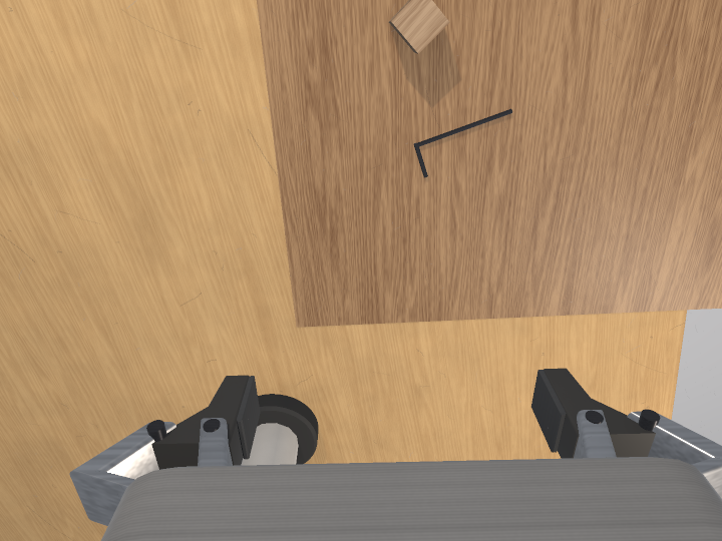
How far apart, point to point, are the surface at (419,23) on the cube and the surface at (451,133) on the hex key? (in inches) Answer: ~3.4 inches
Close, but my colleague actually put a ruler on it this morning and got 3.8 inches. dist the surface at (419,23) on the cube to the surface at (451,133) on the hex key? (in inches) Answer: 3.8 inches
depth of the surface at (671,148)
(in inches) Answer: ~17.2 inches
